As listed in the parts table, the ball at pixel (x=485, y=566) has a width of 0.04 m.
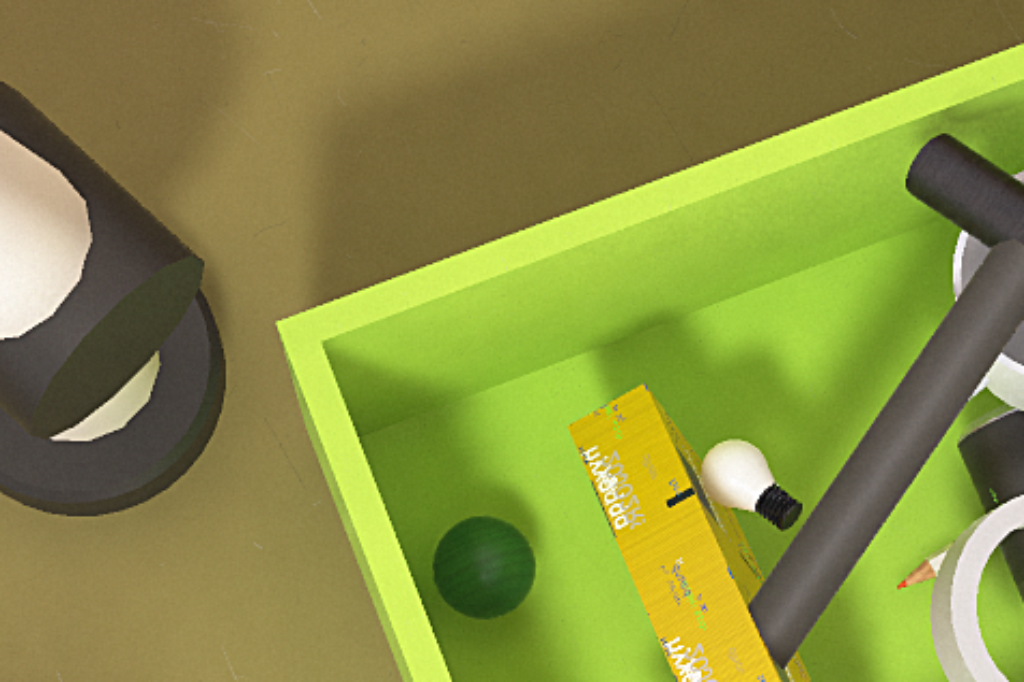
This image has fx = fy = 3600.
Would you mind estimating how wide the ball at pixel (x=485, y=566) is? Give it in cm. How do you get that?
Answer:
Physical size = 4.0 cm, as given
So the width is 4.0 cm.
